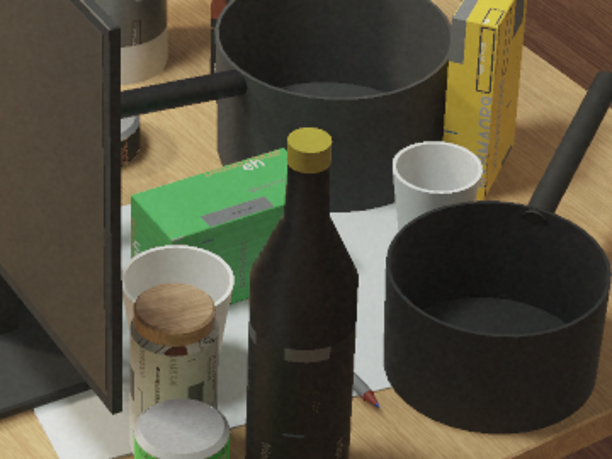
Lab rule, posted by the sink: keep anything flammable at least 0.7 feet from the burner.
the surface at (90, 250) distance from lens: 6.2 feet.
